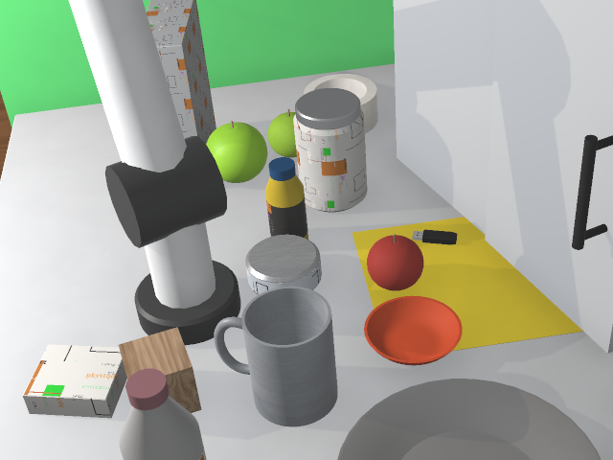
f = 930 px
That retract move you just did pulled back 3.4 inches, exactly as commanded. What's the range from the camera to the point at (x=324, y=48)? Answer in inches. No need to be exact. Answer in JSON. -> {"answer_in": 57}
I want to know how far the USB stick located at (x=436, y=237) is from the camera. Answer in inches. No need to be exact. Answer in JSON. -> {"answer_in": 43}
